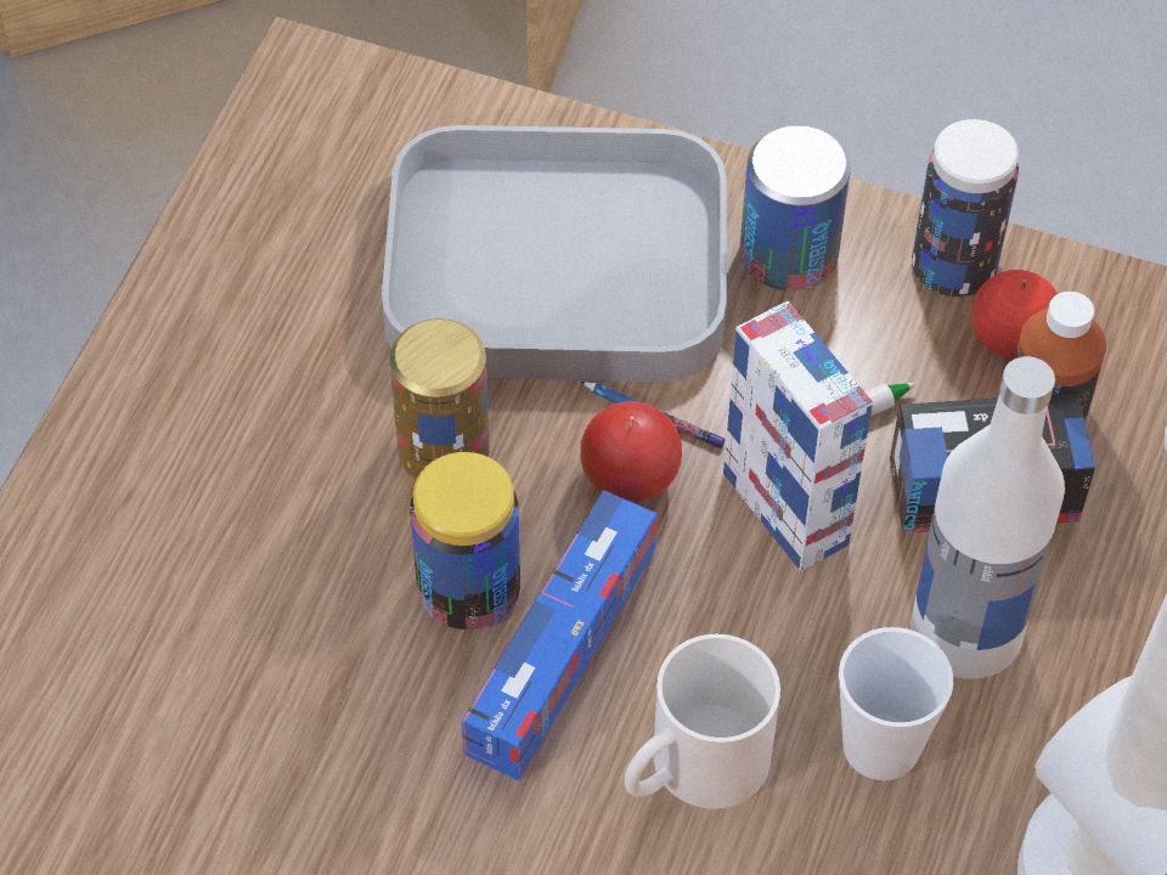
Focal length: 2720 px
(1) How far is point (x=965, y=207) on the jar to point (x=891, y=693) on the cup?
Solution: 0.36 m.
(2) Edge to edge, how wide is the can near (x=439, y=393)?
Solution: 0.06 m.
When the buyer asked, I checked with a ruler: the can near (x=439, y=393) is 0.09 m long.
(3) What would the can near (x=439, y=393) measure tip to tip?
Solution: 0.09 m.
